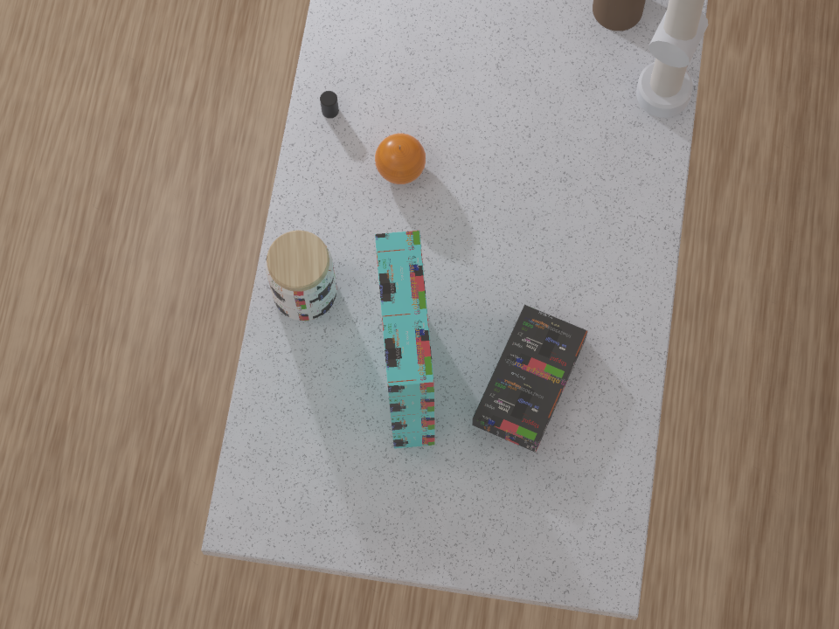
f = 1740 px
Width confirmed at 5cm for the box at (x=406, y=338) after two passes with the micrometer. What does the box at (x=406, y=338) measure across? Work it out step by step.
Real span ≈ 5.0 cm (as stated)
So the width is 5.0 cm.
